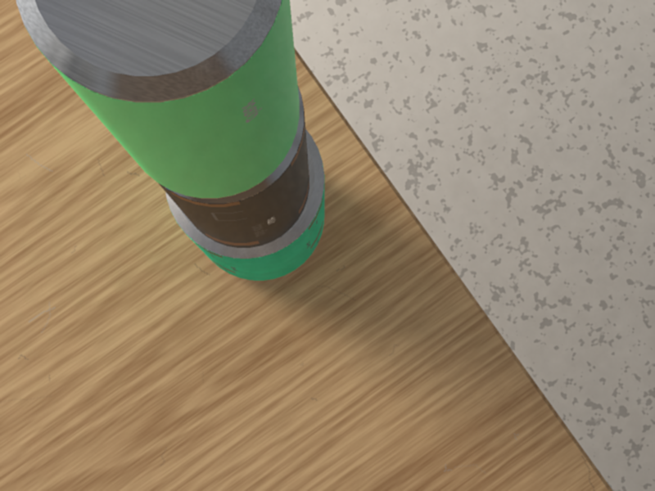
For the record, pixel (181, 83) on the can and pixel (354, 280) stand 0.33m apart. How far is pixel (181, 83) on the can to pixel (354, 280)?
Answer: 0.33m
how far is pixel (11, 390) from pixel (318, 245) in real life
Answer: 0.144m
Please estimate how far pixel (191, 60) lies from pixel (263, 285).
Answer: 0.33m
